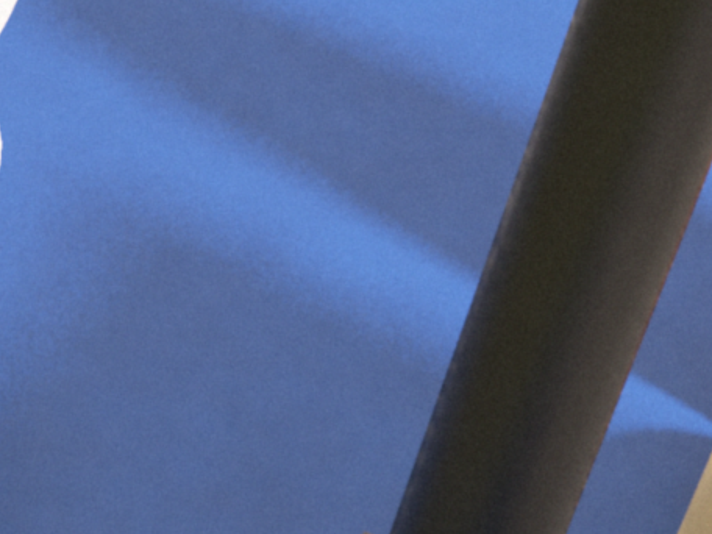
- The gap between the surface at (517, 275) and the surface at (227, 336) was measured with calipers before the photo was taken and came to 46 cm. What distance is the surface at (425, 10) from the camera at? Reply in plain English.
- 208 cm.
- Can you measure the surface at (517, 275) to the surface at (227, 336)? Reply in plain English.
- I get 46 cm.
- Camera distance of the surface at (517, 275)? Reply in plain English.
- It's 145 cm away.
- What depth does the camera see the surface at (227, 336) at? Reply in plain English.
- That's 190 cm.
